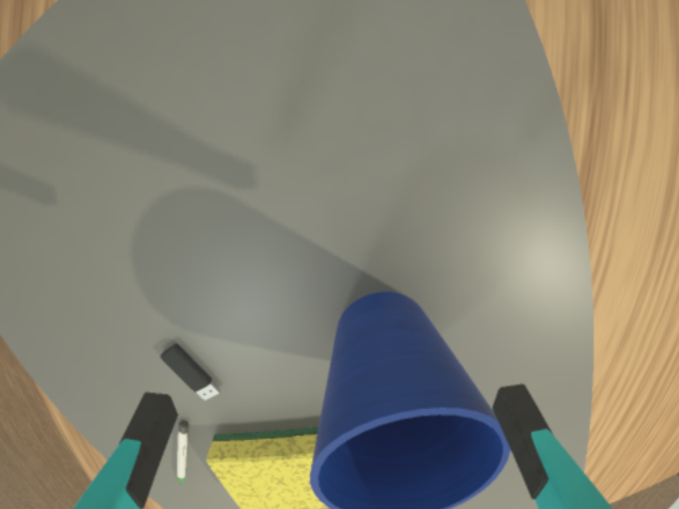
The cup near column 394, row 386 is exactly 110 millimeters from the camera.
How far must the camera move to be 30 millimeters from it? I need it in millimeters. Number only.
80
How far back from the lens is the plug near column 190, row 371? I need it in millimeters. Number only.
197
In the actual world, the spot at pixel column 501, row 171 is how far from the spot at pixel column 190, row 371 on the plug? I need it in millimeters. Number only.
203
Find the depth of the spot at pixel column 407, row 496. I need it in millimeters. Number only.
132
